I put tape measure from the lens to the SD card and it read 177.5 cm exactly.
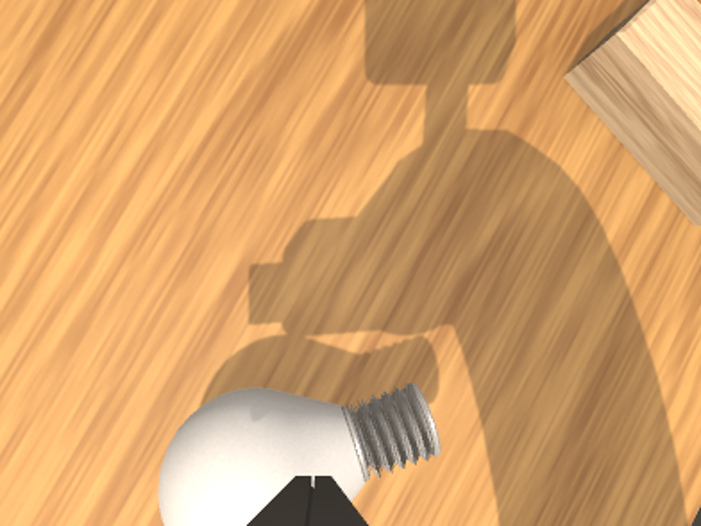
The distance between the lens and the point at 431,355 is 19.4 cm.
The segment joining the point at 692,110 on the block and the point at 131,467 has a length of 23.5 cm.
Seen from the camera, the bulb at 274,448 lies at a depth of 13.5 cm.
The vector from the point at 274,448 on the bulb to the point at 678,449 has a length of 17.3 cm.
